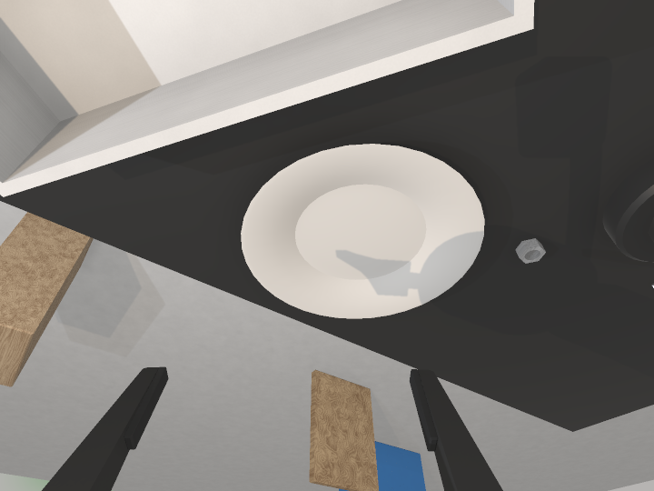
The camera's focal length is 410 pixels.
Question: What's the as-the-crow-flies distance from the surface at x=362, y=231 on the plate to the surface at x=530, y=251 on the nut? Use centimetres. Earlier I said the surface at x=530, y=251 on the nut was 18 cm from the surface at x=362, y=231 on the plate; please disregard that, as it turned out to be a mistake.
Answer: 13 cm

